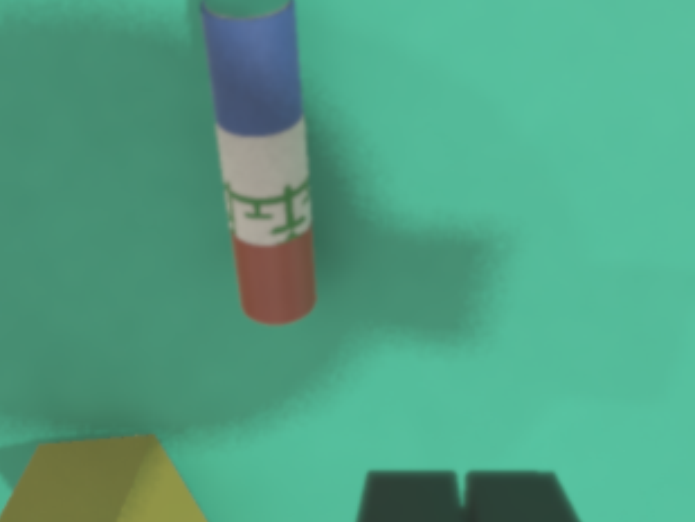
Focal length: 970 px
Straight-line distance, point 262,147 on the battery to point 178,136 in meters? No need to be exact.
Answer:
0.02
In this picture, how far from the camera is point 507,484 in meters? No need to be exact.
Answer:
0.08
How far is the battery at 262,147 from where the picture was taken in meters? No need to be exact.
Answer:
0.11
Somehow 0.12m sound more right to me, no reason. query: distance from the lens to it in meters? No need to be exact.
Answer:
0.11
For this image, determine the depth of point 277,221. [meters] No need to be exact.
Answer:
0.12
